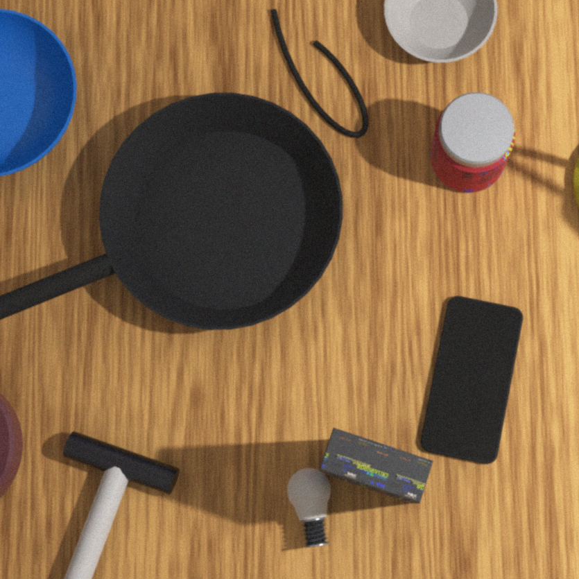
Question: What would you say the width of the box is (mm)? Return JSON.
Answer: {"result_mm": 38}

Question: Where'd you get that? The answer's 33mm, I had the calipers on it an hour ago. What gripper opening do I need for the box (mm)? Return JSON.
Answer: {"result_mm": 33}

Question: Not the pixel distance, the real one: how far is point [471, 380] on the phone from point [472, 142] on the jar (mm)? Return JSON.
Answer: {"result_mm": 200}

